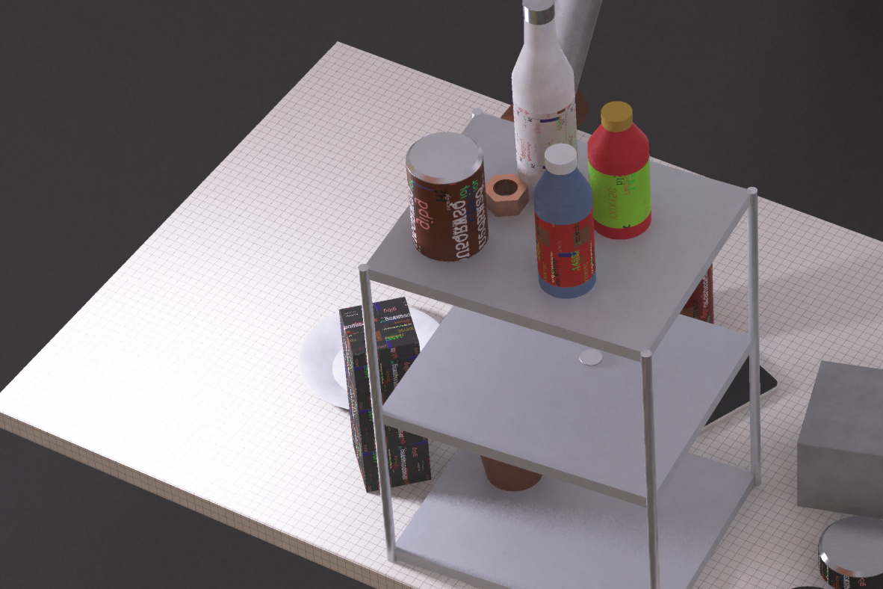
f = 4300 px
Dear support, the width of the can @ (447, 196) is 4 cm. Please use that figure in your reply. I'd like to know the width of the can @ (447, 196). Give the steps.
Real span ≈ 4.0 cm (given)
Answer: 4.0 cm
